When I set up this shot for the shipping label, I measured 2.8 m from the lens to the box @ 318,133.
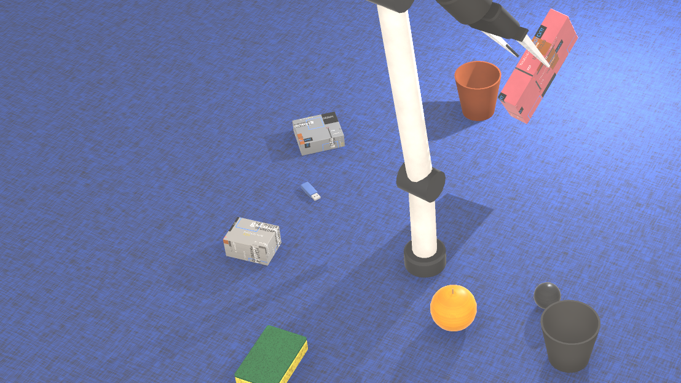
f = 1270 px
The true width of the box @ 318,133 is 0.1 m.
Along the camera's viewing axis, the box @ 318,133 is 2.8 m out.
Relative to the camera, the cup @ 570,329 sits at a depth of 2.3 m.
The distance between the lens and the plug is 2.7 m.
